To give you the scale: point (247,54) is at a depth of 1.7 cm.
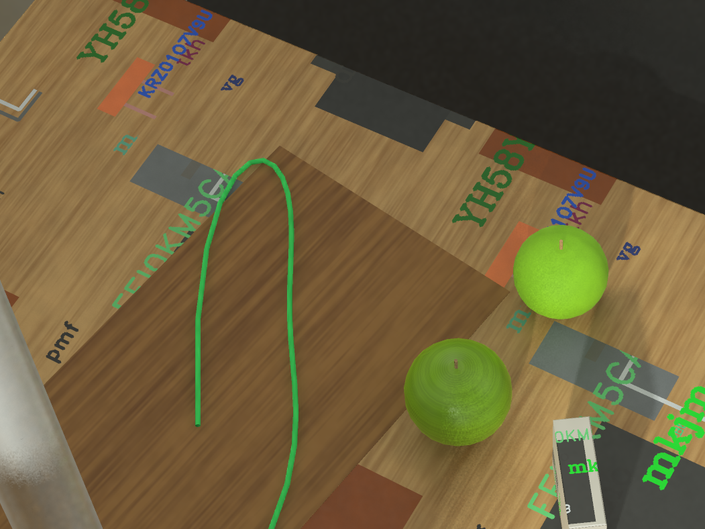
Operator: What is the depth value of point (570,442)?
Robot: Looks like 1.39 m.
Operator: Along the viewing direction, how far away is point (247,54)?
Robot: I think there's been a mix-up: it looks like 1.7 m, not 1.7 cm.
